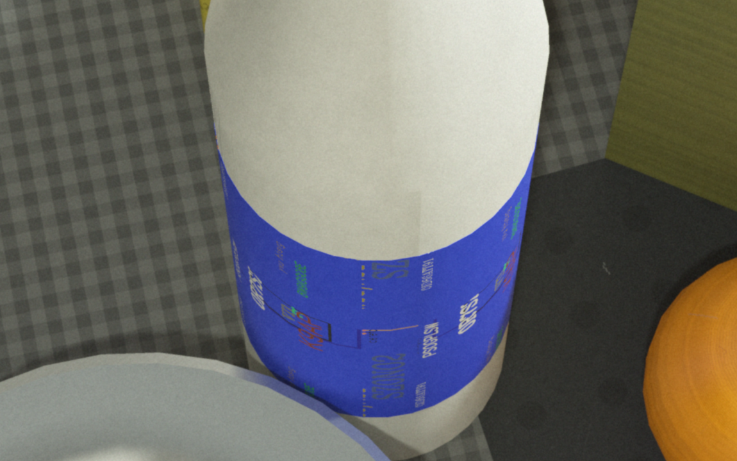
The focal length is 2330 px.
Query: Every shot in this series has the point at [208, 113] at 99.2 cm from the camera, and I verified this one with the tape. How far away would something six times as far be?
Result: 595.2 cm
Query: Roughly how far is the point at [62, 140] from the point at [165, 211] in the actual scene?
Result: Roughly 5.5 cm
